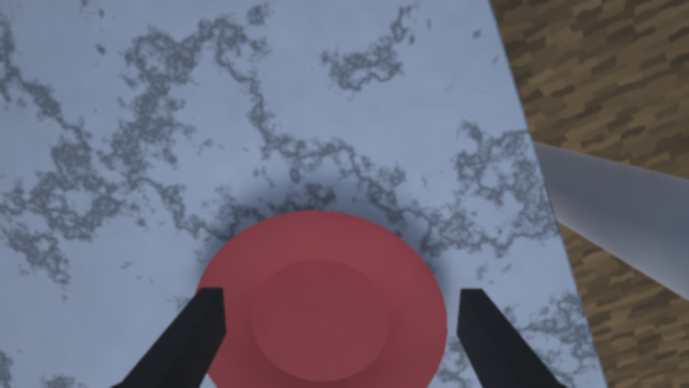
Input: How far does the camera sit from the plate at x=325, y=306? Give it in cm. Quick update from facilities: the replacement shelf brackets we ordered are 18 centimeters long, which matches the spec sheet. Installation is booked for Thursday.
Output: Approximately 24.3 centimeters.
